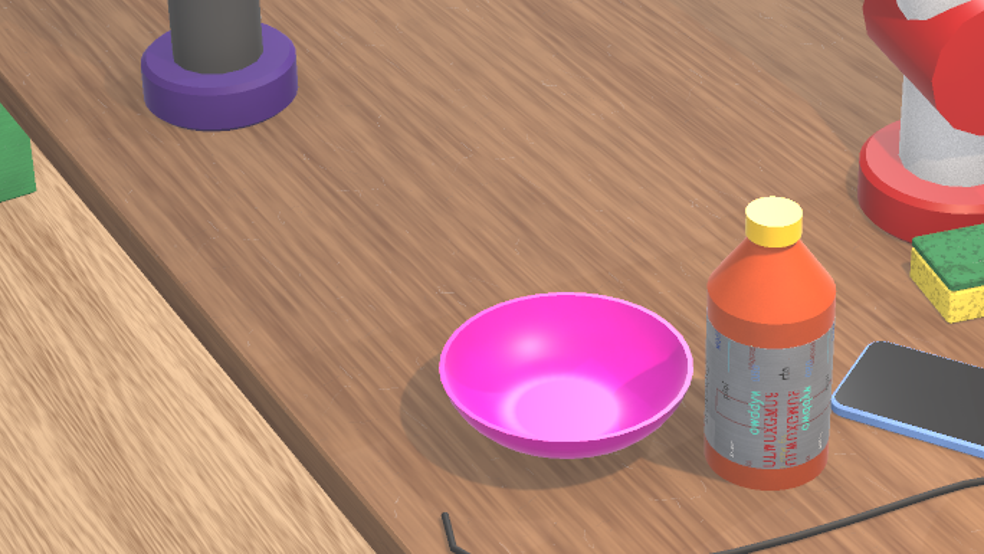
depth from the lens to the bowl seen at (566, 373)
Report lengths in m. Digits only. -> 1.49
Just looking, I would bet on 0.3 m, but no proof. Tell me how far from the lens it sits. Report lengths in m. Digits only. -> 1.49
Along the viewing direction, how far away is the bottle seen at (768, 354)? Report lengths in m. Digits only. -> 1.35
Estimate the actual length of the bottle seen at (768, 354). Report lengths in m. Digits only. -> 0.17
